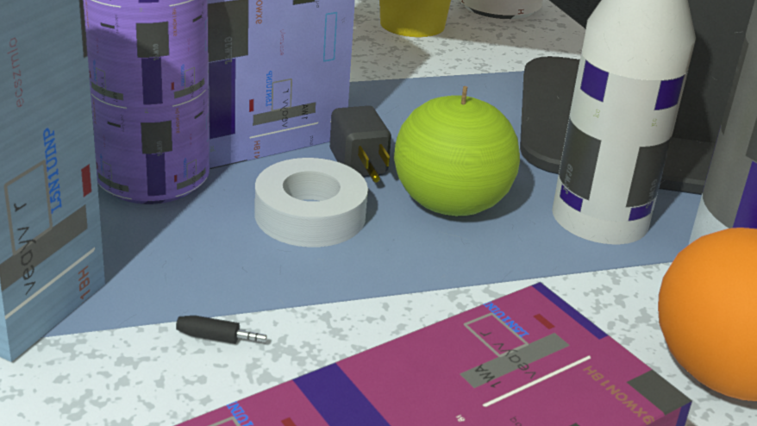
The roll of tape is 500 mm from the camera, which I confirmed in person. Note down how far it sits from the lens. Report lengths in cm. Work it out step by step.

Depth = 50.0 cm (given)
So the depth is 50.0 cm.
